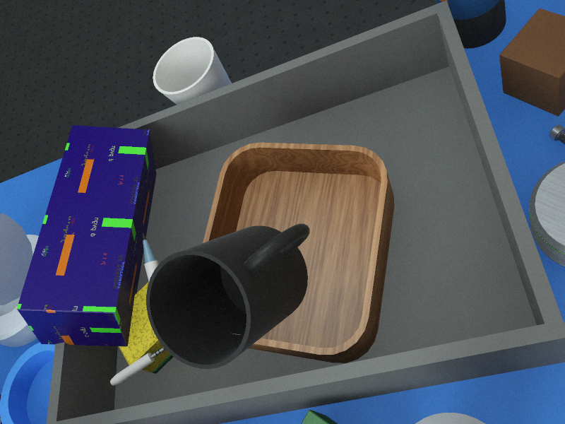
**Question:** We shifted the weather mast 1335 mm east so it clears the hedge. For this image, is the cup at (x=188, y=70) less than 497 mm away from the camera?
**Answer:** nope

